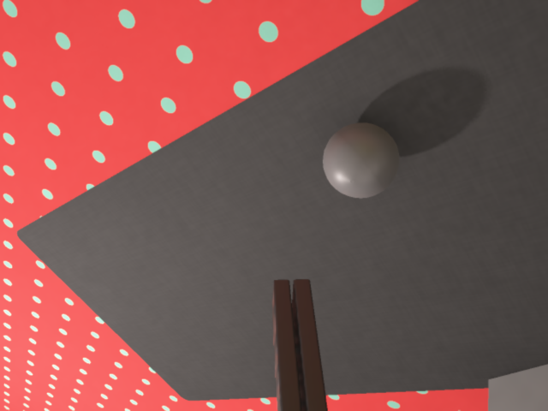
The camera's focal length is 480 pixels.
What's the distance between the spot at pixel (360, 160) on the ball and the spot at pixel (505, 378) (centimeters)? 17.7 centimeters
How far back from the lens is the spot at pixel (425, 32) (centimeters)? 18.1 centimeters
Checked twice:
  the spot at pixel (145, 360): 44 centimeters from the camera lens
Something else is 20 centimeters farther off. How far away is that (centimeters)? 64 centimeters
